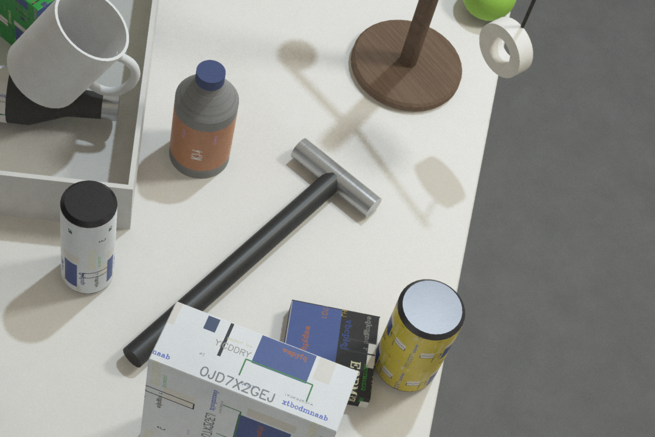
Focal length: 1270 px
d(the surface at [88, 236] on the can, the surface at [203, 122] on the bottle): 188 mm.
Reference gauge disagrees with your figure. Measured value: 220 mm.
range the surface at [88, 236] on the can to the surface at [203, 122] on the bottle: 220 mm.
